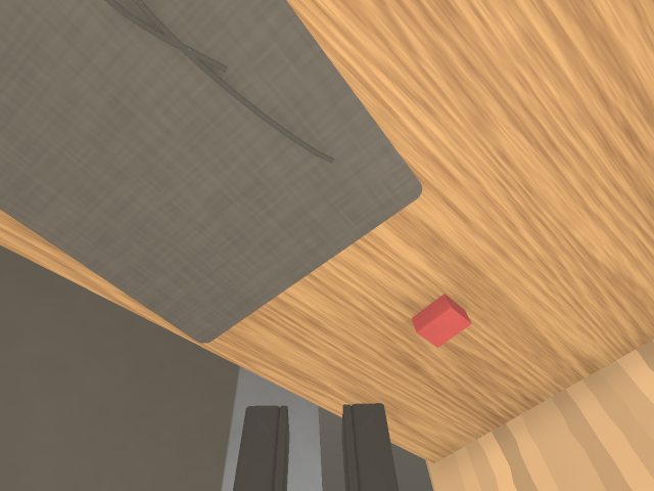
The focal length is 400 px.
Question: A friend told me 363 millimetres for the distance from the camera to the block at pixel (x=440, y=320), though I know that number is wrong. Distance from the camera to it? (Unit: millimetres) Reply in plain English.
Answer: 401 millimetres, roughly.

